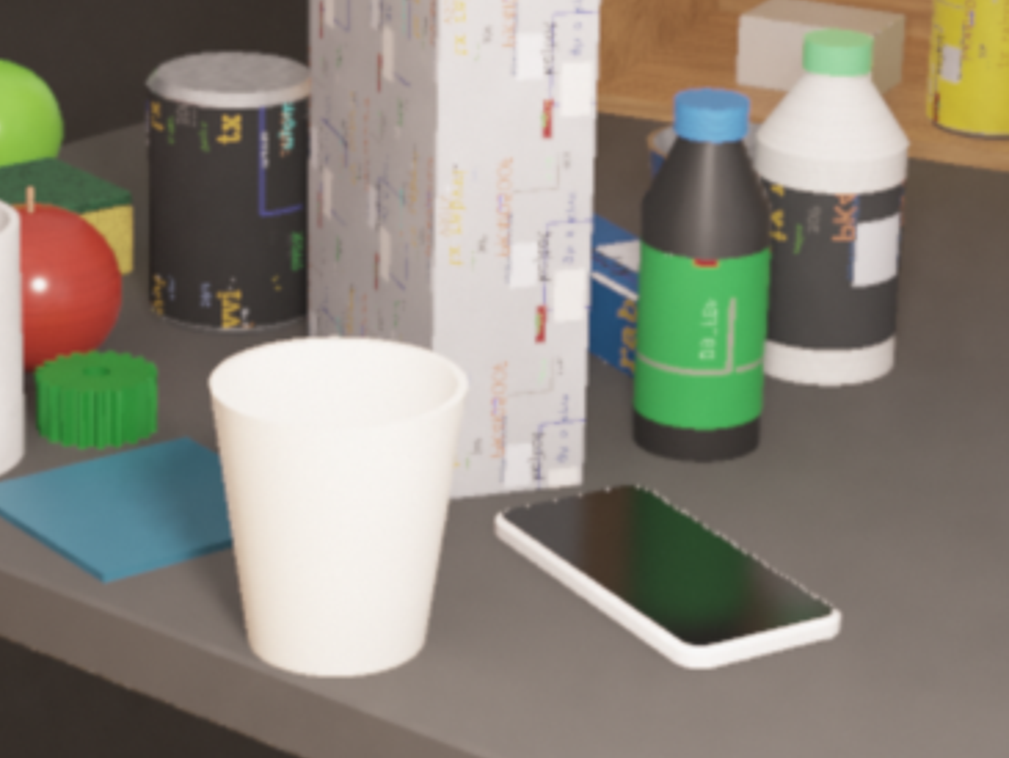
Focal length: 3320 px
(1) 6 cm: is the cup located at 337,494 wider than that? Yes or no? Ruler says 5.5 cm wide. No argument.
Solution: No
